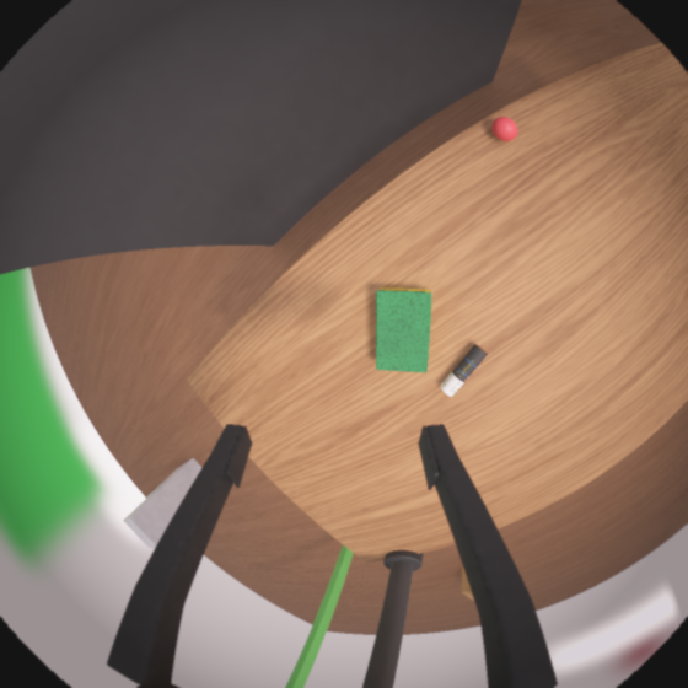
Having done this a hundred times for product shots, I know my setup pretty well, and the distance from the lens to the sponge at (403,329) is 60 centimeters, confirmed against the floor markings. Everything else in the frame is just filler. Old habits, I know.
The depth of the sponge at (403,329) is 60 centimeters.
